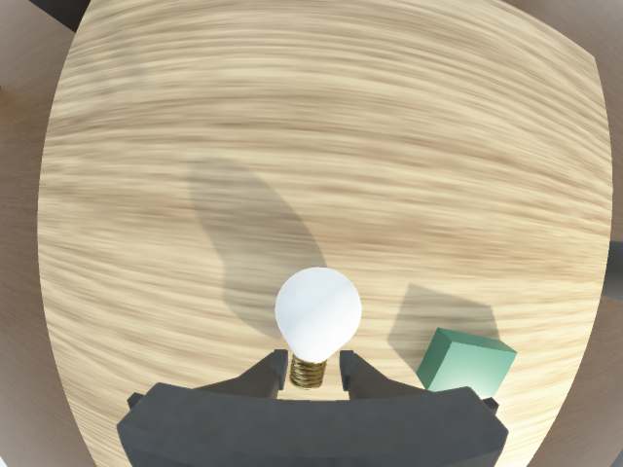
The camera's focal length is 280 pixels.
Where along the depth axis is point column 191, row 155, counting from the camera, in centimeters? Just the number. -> 20.5
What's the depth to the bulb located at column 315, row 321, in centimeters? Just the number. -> 15.5
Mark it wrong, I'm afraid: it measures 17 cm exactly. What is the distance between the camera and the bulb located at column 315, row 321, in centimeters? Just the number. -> 17
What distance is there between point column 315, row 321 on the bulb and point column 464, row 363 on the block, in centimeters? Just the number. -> 15.3
